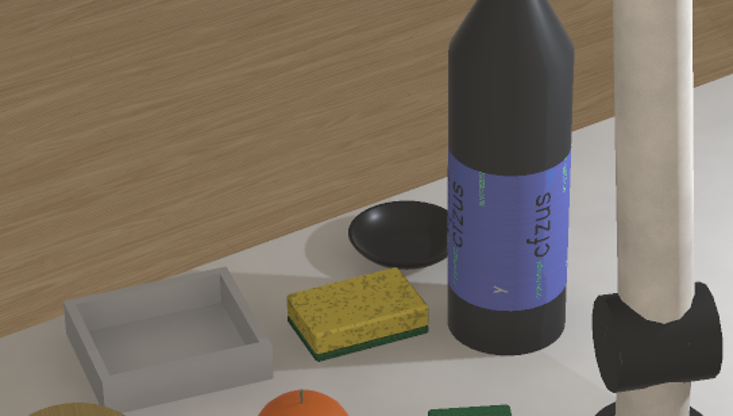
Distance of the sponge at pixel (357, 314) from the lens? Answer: 1.95 metres
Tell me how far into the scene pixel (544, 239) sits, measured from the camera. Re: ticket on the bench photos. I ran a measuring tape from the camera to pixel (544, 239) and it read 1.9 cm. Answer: 1.9 cm can't be right. It looks like about 1.9 metres.
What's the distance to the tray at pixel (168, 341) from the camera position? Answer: 1.96 metres
